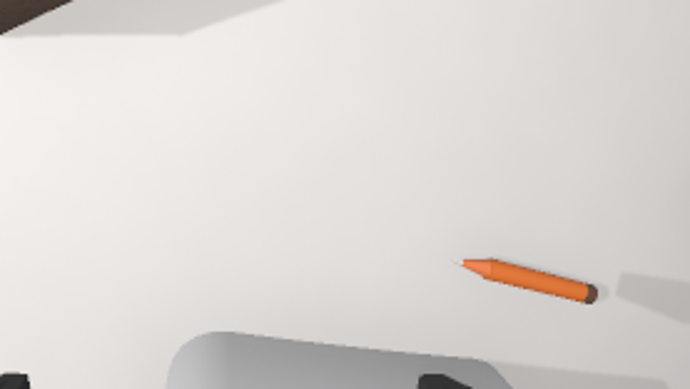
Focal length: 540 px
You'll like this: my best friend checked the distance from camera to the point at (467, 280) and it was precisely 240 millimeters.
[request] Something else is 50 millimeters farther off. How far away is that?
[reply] 290 millimeters
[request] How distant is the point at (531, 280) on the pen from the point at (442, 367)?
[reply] 56 millimeters
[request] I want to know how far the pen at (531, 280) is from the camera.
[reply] 236 millimeters
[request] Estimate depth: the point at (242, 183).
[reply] 211 millimeters
